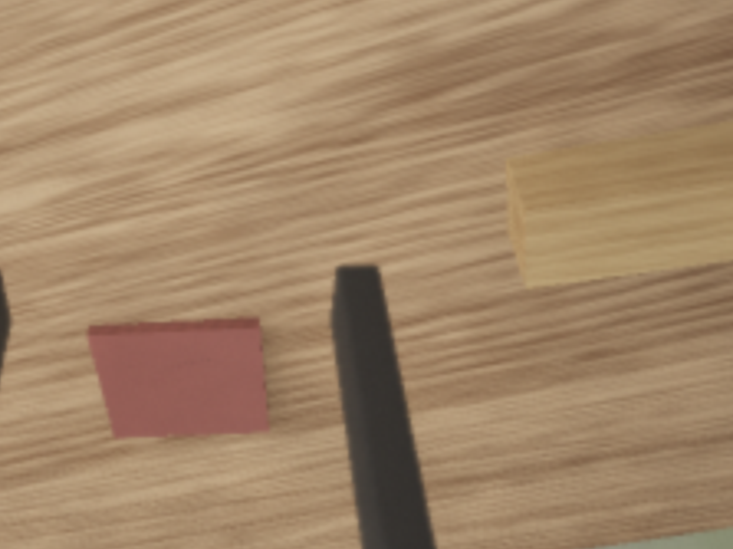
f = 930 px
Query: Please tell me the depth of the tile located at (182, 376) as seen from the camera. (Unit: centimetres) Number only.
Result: 38.6
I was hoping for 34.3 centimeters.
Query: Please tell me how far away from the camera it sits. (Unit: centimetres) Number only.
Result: 38.6
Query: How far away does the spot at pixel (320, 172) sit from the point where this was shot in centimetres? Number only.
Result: 32.4
